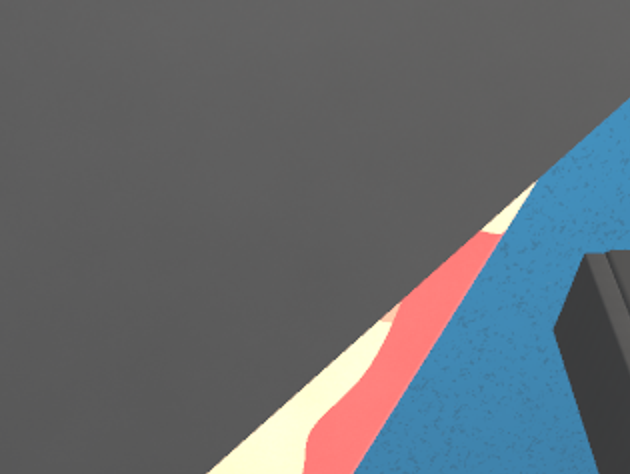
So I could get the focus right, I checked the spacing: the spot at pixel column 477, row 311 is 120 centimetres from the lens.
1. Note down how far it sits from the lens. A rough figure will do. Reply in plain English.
The spot at pixel column 477, row 311 sits 120 centimetres from the camera.
